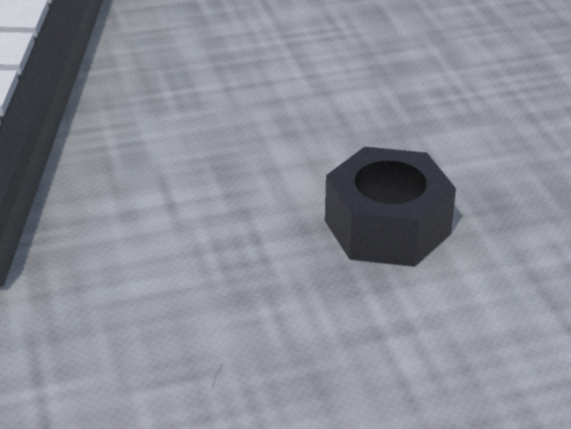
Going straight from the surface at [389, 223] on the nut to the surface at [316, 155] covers 4.6cm.
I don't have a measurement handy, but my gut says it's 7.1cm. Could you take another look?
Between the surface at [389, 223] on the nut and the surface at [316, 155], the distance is 4.6cm.
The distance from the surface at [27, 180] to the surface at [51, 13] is 7.1cm.
